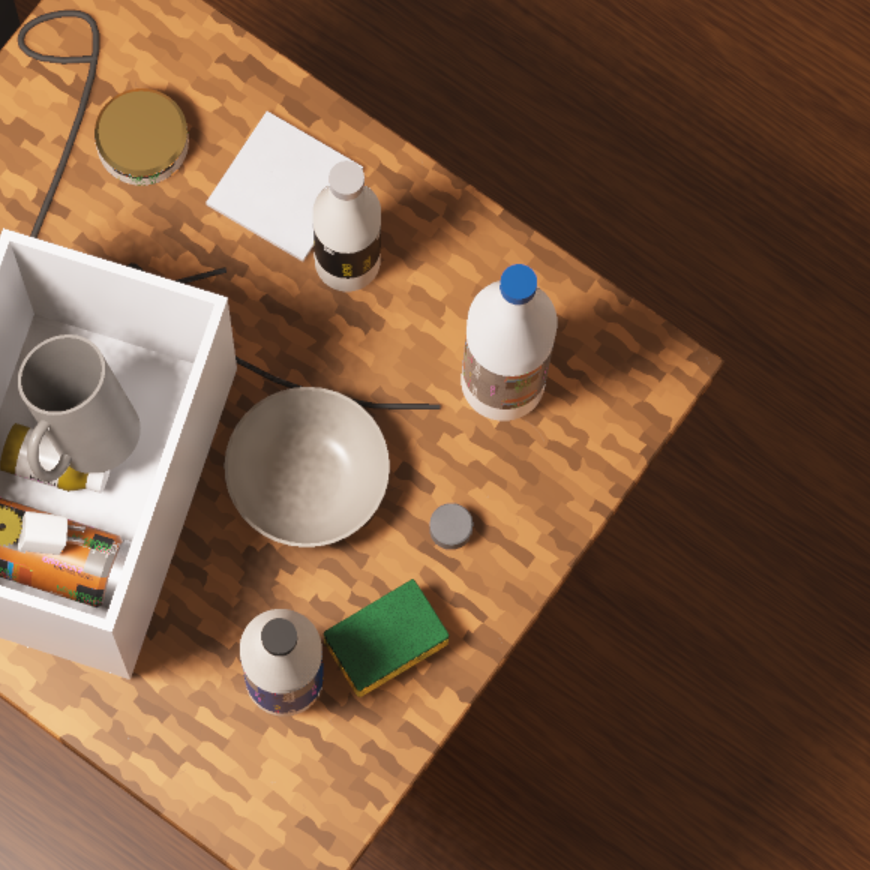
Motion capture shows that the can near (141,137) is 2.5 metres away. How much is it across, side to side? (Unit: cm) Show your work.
Depth = 250.0 cm (from the question)
Edges: (95, 137), (188, 137)
Size in pixels = 188 - 95 = 93 px
Focal length: about 3230 px
Real size = depth * size in pixels / focal length = 250.0 * 93 / 3230 = 7.2 cm
